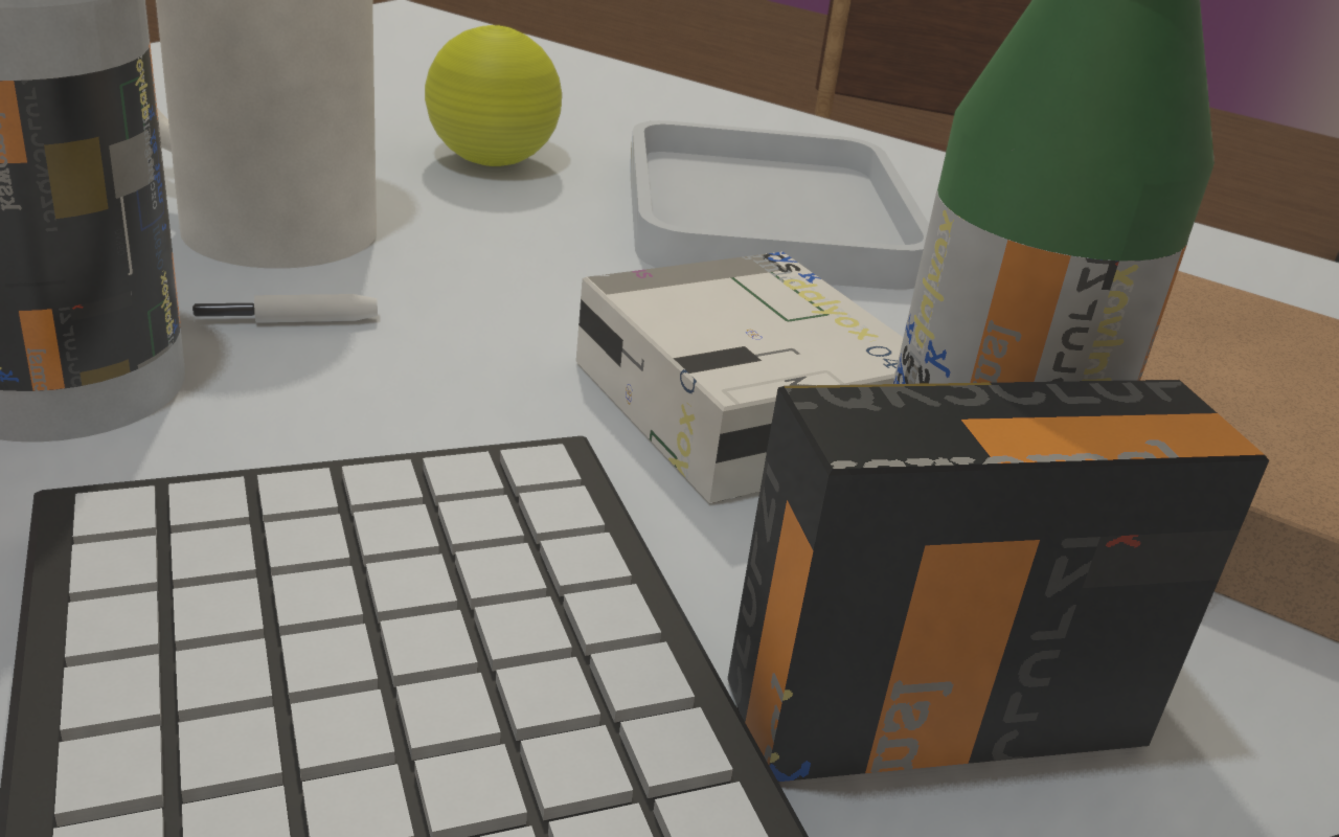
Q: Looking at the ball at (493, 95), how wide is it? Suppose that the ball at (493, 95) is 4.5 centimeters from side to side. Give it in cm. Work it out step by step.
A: Actual size: about 4.5 cm (given)
Answer: 4.5 cm
